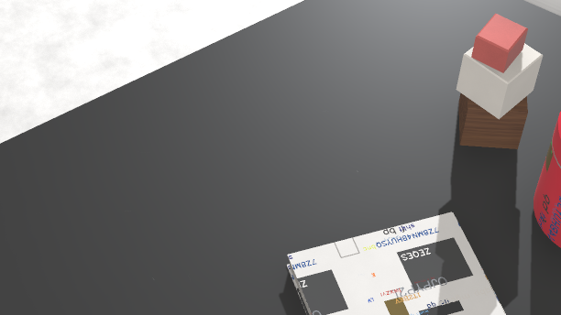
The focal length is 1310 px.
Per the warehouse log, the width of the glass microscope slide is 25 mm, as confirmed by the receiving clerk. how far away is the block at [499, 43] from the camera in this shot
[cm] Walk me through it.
Physical size: about 3.2 cm
Edge pixels: (479, 33), (519, 52)
Size in pixels = sqrt((519 - 479)^2 + (52 - 33)^2) = 44 px
Distance = focal length * physical size / size in pixels = 1310 * 3.2 / 44 = 95.3 cm
